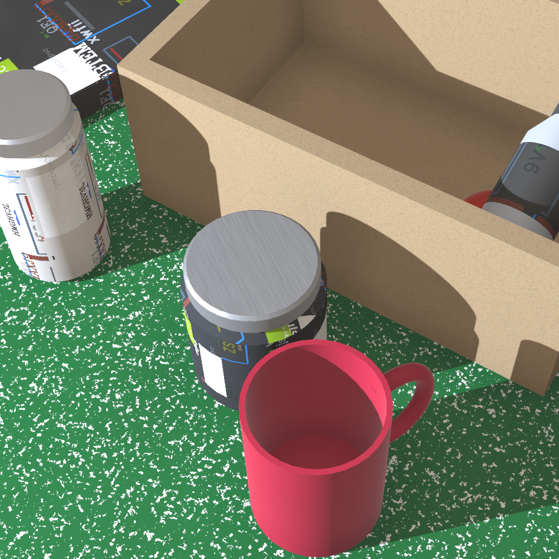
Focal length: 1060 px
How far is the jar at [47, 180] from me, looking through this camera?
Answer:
61.2 centimeters
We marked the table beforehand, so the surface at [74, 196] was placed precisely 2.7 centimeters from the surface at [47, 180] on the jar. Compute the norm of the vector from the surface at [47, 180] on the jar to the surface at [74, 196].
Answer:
2.7 centimeters
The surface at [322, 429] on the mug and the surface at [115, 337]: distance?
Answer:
14.7 centimeters
